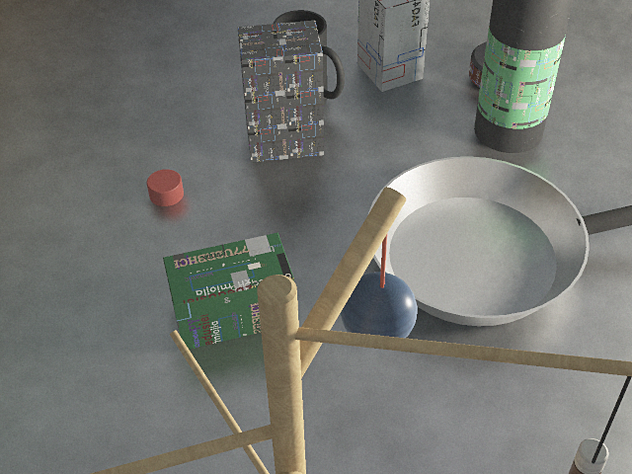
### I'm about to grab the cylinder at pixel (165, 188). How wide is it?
40 mm

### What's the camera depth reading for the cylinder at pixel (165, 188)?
1062 mm

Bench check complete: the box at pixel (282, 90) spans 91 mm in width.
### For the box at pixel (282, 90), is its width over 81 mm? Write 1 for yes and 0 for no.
1

